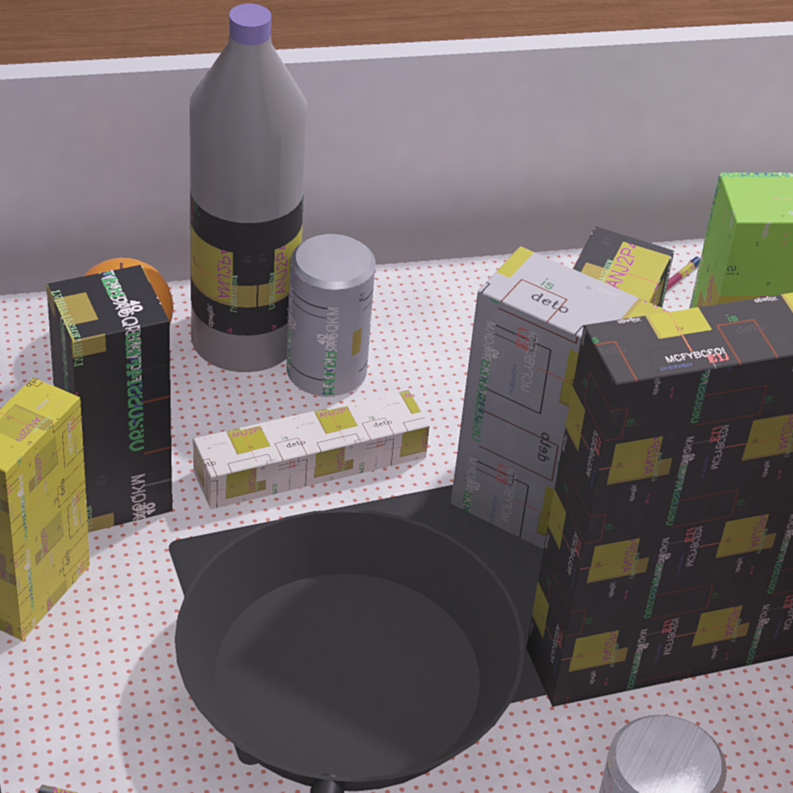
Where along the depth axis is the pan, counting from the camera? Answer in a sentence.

The camera is 1.38 meters from the pan.

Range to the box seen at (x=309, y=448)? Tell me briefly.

Close to 1.48 meters.

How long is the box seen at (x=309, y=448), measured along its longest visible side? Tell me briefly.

Roughly 0.18 meters.

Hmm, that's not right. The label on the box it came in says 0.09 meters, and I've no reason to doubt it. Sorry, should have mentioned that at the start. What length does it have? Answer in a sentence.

I'll go with the given 0.09 meters.

